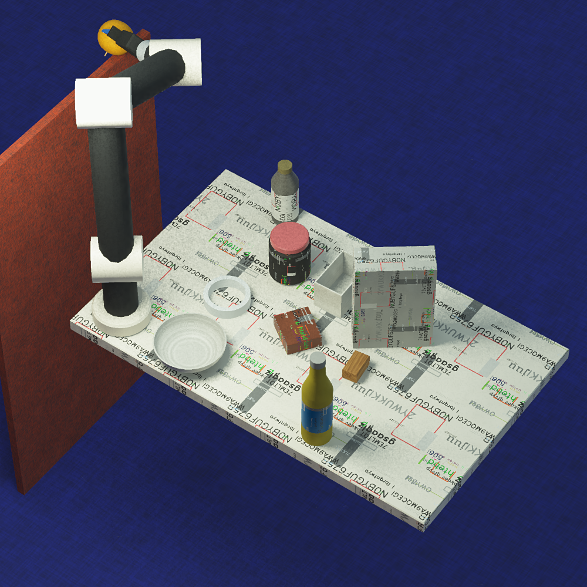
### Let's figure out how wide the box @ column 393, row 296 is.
Roughly 0.16 meters

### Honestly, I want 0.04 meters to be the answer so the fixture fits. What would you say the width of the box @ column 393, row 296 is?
Roughly 0.16 meters

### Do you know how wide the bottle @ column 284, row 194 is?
Roughly 0.06 meters

